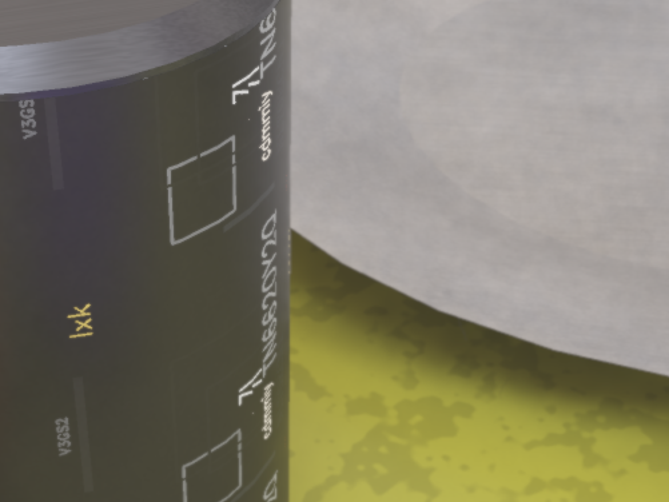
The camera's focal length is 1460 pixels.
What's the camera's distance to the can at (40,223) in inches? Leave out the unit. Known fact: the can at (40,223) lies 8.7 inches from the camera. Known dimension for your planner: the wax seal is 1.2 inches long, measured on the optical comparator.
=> 8.7
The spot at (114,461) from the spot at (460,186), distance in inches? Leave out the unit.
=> 7.8
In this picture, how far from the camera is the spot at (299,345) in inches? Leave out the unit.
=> 14.7
